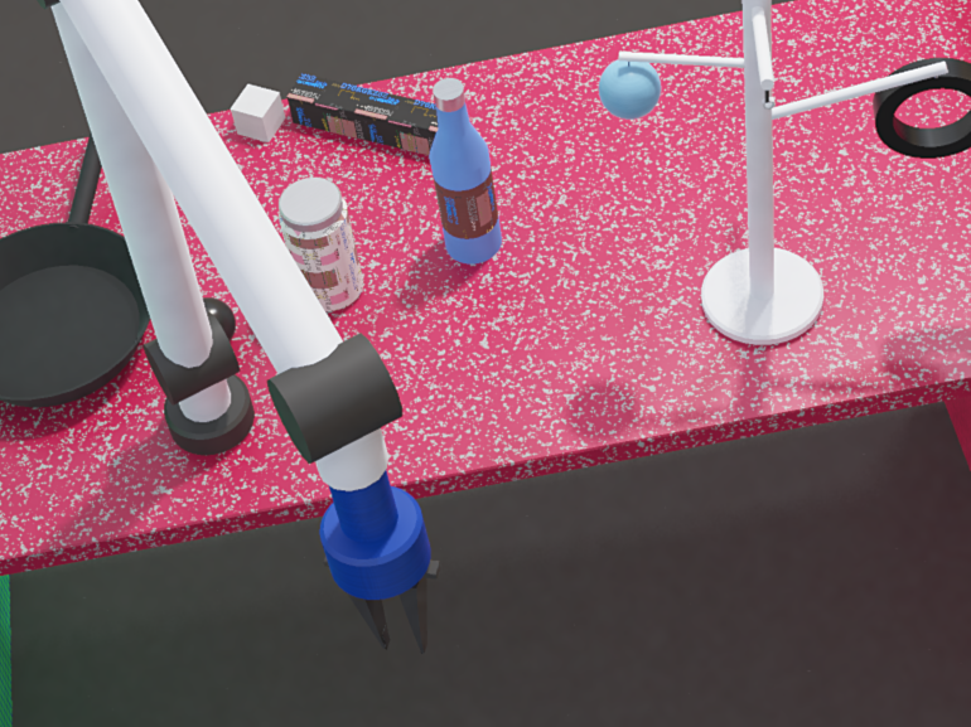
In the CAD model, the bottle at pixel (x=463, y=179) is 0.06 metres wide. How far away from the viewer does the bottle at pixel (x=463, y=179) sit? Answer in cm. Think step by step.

Real span = 6.0 cm (your figure)
Edge pixels: (432, 175), (489, 166)
Span in pixels = √((489 − 432)² + (175 − 166)²) = 58 px
Focal length ≈ 2220 px
Depth = focal length × real span ÷ span in pixels = 2220 × 6.0 ÷ 58 = 229.7 cm
